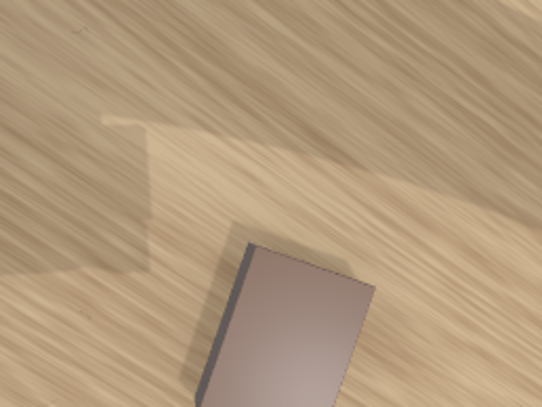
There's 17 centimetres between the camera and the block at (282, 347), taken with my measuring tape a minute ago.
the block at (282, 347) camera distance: 17 centimetres
